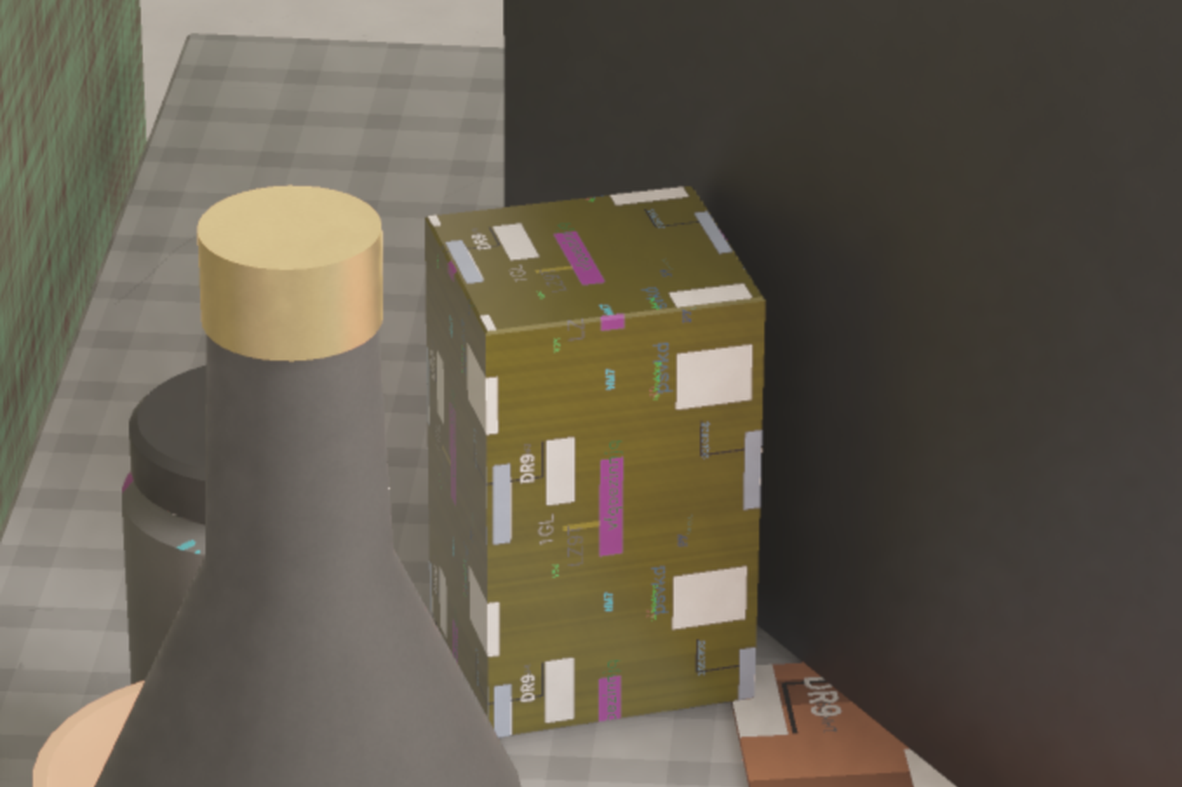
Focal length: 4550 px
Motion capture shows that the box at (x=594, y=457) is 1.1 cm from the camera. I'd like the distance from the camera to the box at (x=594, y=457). It looks closer to 1.124 m, so I'd double-check that 1.1 cm.
